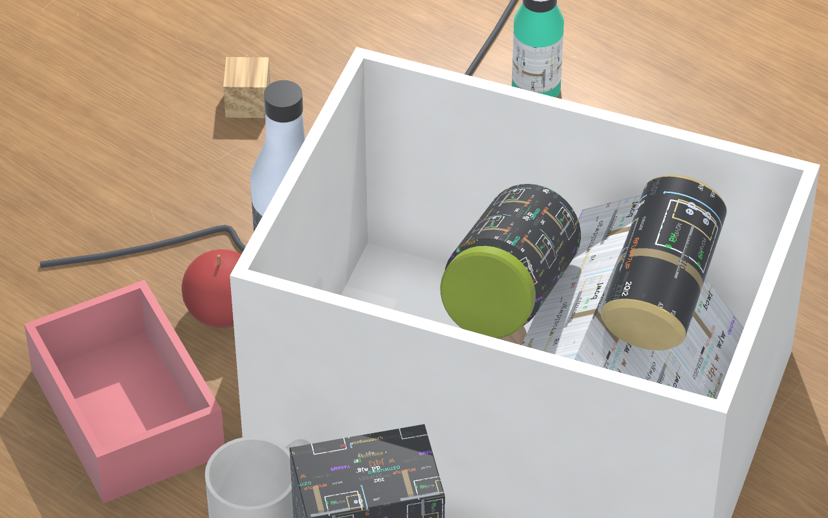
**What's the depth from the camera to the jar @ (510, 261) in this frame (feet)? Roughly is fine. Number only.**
7

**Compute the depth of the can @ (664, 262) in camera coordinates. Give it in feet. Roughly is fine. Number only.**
7

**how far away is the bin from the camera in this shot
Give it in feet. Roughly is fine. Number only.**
7

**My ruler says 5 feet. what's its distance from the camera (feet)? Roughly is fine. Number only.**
5

